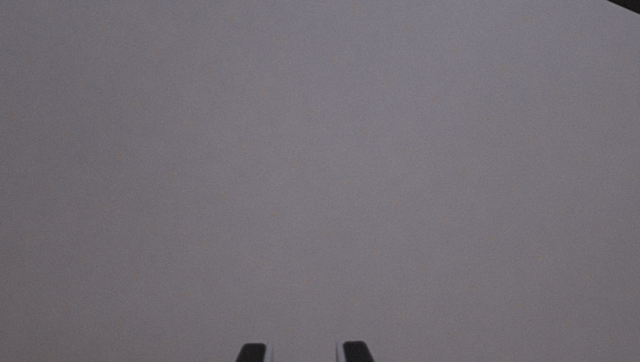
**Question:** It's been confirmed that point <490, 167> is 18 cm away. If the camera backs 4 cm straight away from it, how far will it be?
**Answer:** 22 cm

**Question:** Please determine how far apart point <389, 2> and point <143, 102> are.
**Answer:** 10.4 cm

